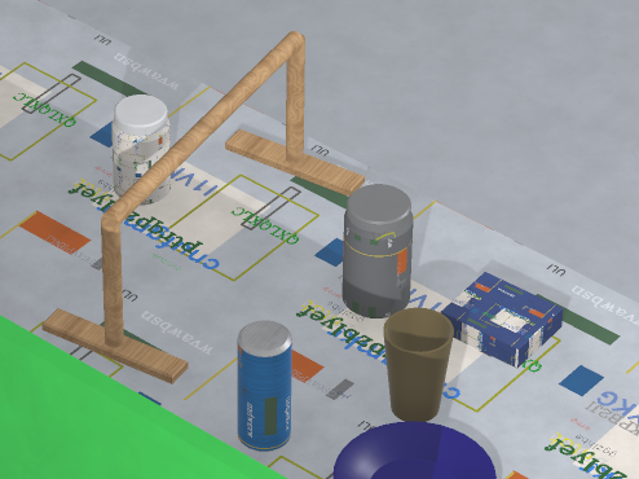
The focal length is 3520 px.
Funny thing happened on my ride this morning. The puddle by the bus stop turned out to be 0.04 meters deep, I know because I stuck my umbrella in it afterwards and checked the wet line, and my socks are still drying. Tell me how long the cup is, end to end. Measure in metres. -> I'd say 0.11 meters.
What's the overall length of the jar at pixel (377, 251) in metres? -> Approximately 0.14 meters.
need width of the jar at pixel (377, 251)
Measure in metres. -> That'd be about 0.07 meters.
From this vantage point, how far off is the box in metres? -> I'd say 3.6 meters.
